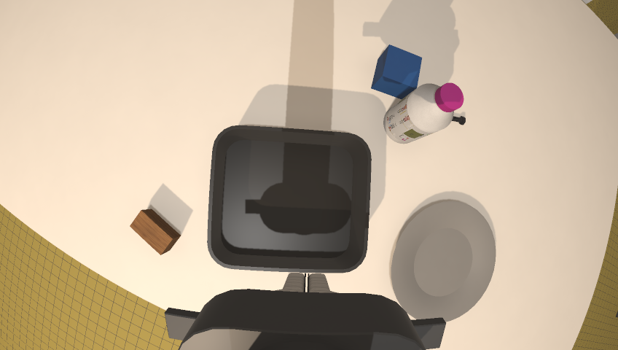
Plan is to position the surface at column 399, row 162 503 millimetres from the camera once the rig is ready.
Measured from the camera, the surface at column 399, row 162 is 437 millimetres away.
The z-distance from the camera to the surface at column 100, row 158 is 387 millimetres.
